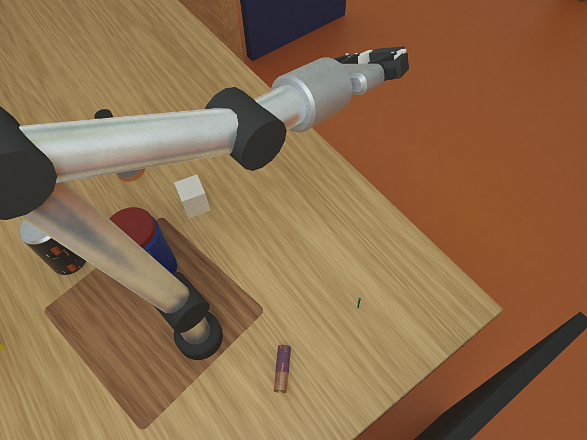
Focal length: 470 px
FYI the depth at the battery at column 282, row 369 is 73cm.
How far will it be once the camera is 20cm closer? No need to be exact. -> That comes to 53cm.
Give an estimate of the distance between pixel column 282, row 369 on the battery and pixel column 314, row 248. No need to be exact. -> 23cm
